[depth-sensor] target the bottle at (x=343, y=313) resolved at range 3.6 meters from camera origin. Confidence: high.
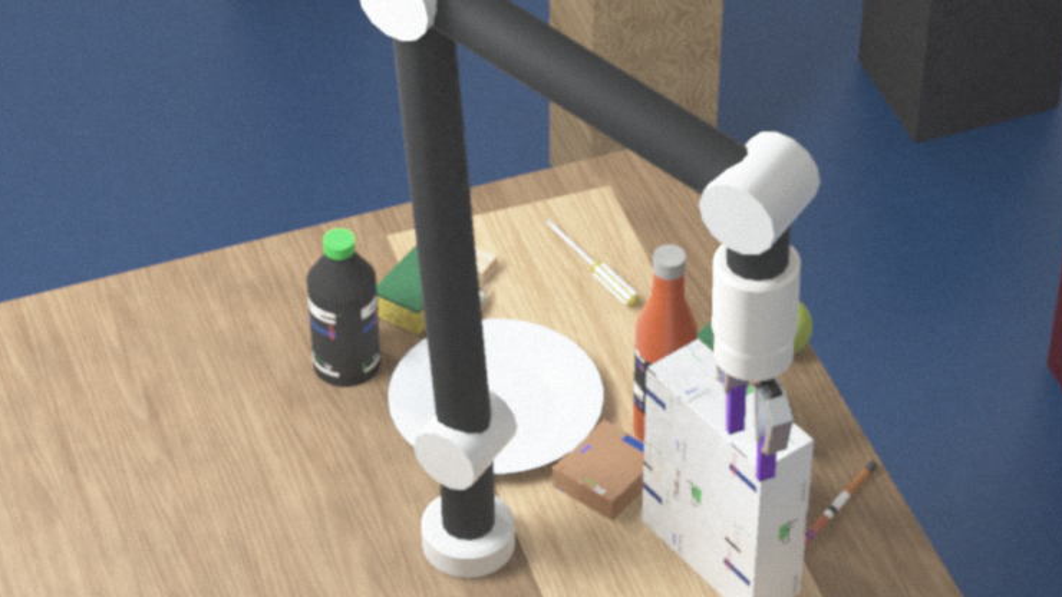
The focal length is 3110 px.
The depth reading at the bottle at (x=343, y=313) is 3.6 meters.
